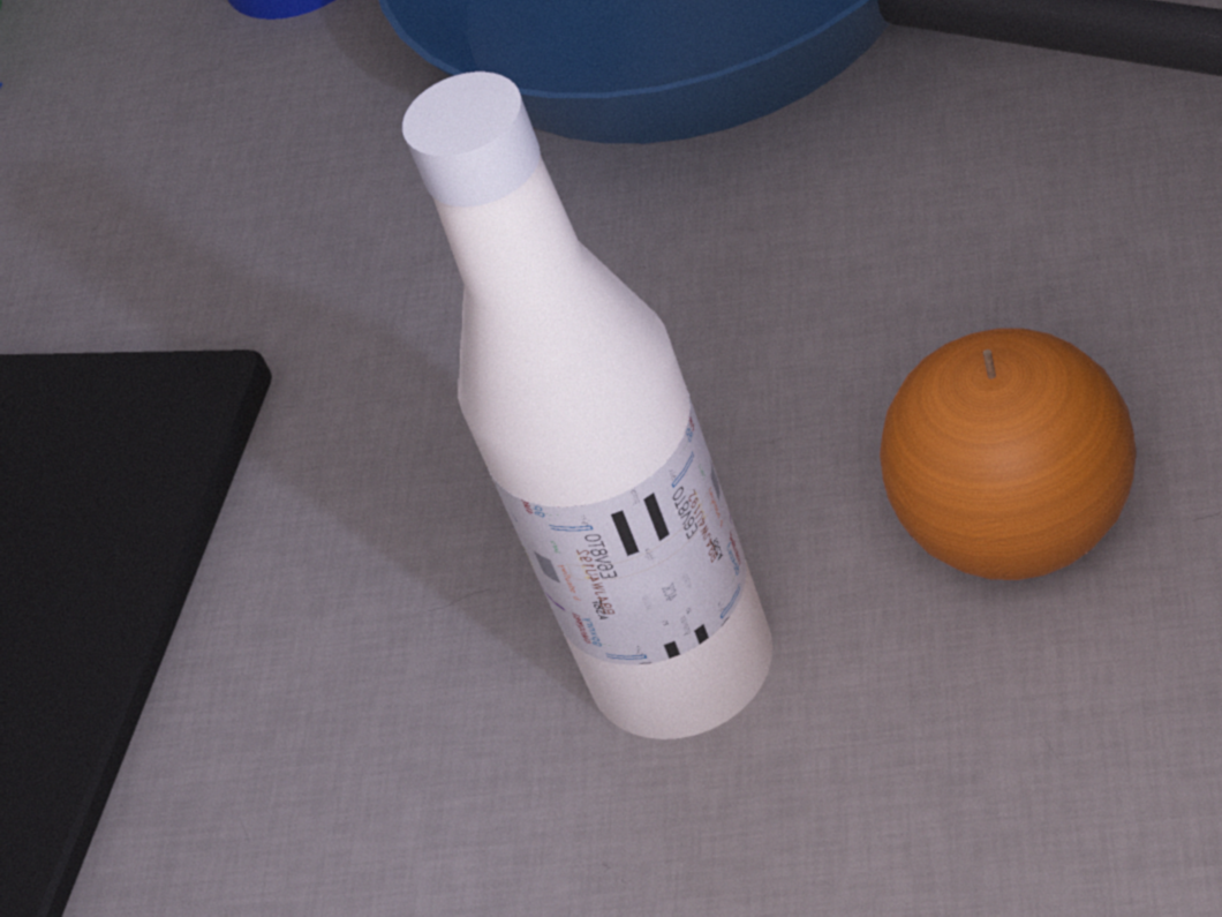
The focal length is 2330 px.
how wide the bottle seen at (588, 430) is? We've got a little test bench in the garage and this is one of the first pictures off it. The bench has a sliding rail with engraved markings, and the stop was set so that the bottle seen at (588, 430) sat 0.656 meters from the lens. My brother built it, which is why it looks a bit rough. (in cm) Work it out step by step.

Distance ≈ 65.6 cm (as stated)
Edge pixels: (475, 440), (678, 369)
Size in the image = √((678 - 475)² + (440 - 369)²) = 215 px
Real size = distance × size in the image / focal length = 65.6 × 215 / 2330 = 6.1 cm
